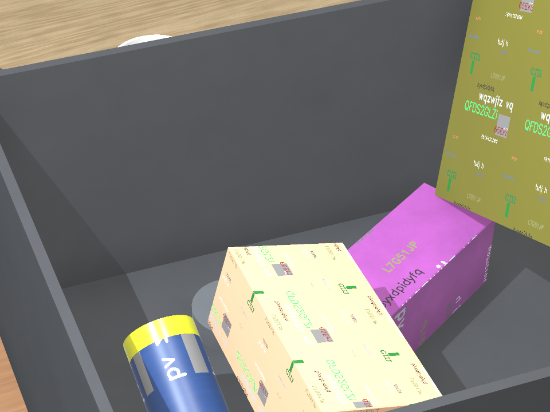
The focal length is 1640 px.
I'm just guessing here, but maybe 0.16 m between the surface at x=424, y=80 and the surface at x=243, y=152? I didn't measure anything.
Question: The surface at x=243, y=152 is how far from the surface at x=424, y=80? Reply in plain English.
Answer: A straight line from the surface at x=424, y=80 to the surface at x=243, y=152 would be 0.158 m long.

